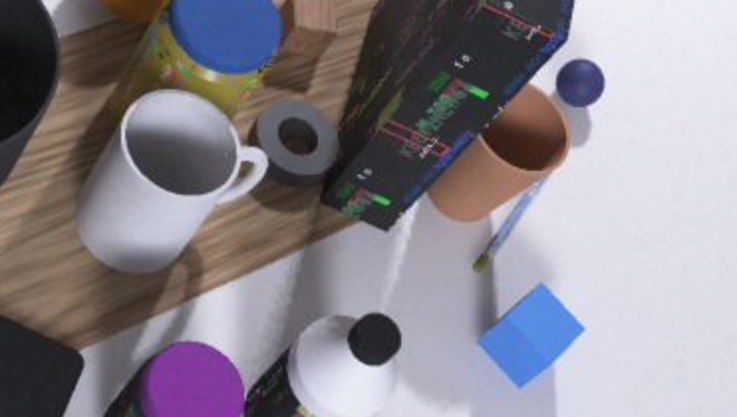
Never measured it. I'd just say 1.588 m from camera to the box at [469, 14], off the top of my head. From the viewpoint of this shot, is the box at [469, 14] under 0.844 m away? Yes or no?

no

